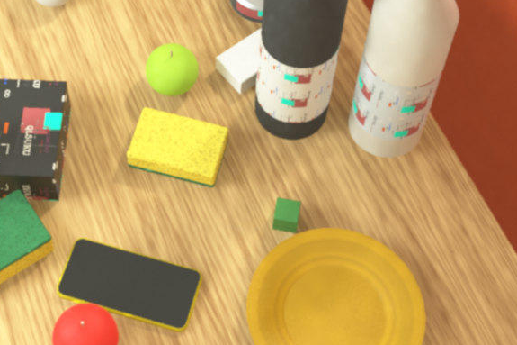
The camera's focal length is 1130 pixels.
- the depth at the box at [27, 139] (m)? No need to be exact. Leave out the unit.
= 1.3
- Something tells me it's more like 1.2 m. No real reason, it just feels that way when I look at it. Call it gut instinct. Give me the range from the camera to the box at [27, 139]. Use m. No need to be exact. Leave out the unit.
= 1.3
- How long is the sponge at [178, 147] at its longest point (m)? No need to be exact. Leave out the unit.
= 0.1
